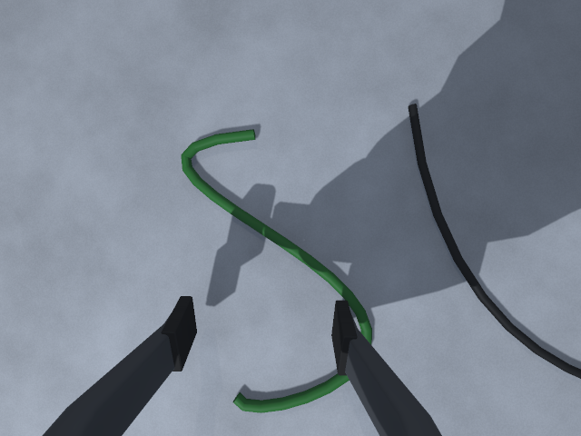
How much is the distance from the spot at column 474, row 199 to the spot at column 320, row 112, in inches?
3.7 in.

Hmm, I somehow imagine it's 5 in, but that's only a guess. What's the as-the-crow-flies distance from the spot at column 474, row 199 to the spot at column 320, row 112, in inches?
3.7 in.

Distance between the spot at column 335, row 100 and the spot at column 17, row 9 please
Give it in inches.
7.9 in.

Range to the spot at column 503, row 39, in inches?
6.1 in.

